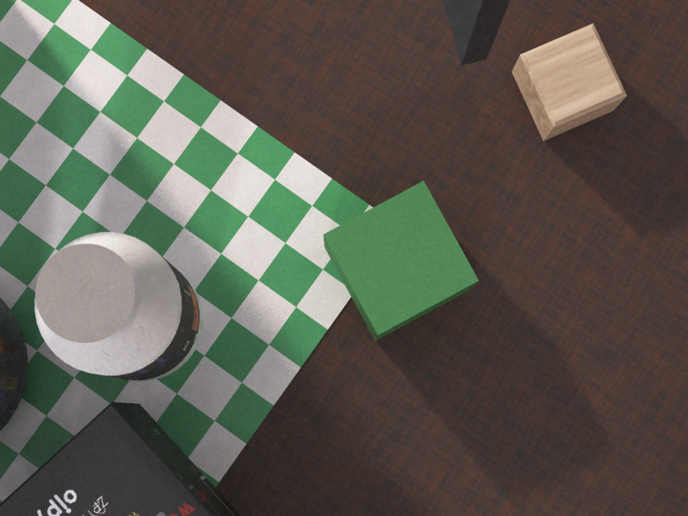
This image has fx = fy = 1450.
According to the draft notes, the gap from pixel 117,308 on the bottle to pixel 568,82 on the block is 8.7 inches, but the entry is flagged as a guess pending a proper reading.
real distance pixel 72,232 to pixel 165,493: 5 inches
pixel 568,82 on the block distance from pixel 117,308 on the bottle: 7.9 inches
